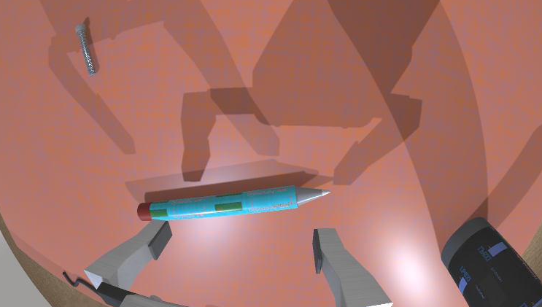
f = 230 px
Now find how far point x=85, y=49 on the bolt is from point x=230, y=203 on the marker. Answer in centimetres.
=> 14cm.
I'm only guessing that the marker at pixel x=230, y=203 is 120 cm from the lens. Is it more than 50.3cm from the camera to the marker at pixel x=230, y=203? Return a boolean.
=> False
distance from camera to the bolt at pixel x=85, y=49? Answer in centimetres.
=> 10.3cm.
